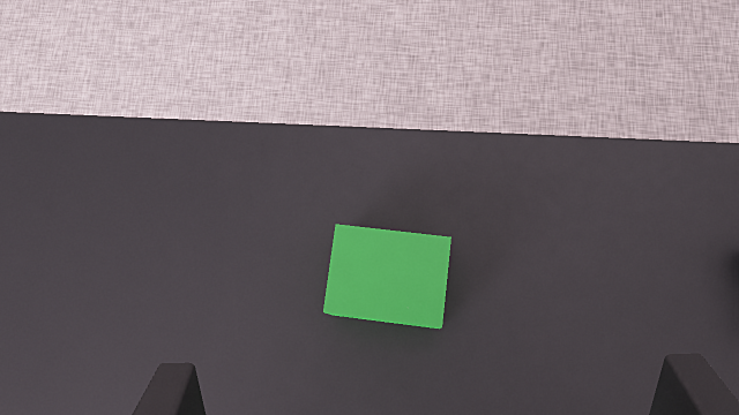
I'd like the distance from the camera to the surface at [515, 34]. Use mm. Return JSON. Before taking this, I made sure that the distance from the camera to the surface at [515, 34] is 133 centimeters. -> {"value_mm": 1330}
